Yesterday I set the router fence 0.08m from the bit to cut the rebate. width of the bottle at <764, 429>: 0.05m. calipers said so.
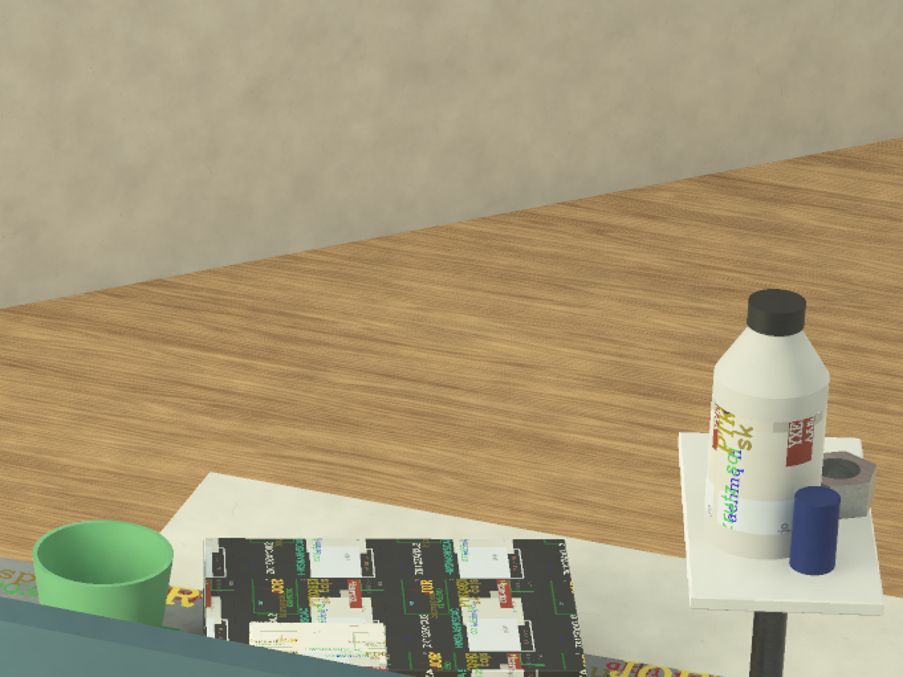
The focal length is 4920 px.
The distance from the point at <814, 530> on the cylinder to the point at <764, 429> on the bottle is 0.05m.
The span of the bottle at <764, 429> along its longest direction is 0.12m.
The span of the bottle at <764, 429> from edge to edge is 0.05m.
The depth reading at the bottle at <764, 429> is 2.15m.
